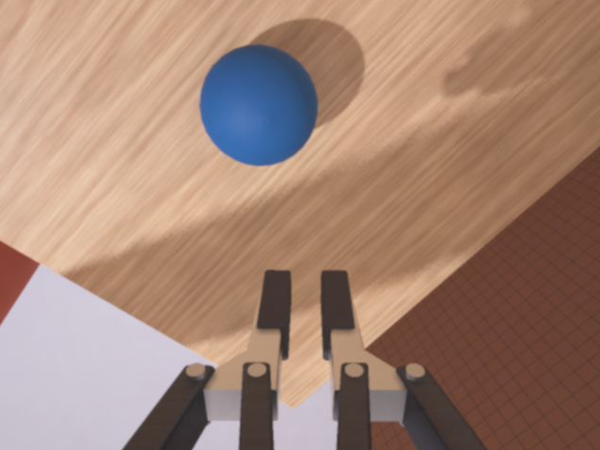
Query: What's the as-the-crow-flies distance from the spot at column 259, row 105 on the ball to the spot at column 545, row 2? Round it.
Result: They're about 20 centimetres apart.
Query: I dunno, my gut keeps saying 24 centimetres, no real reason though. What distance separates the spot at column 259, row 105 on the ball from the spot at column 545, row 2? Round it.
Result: Somewhere around 20 centimetres.
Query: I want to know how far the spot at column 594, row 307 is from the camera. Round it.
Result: 40 centimetres.
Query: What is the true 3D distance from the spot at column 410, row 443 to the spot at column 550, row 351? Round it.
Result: That's roughly 16 centimetres.
